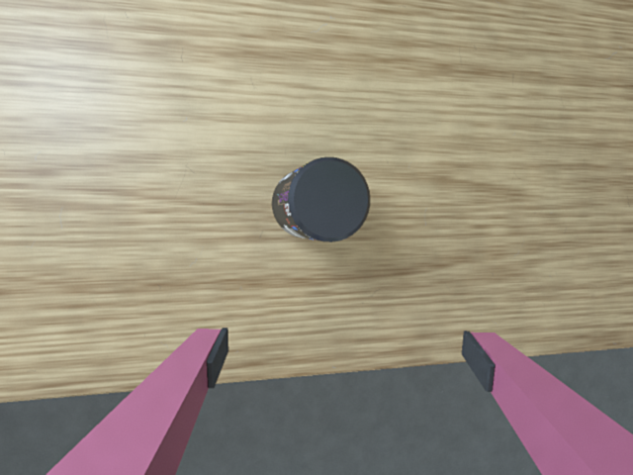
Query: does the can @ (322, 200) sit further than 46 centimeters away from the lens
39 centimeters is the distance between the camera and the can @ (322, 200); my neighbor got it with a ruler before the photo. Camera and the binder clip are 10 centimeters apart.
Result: No.
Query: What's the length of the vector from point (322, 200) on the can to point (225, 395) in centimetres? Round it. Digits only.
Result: 111
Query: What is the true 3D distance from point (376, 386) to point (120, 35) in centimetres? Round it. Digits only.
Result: 127
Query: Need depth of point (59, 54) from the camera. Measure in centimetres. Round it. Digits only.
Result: 44
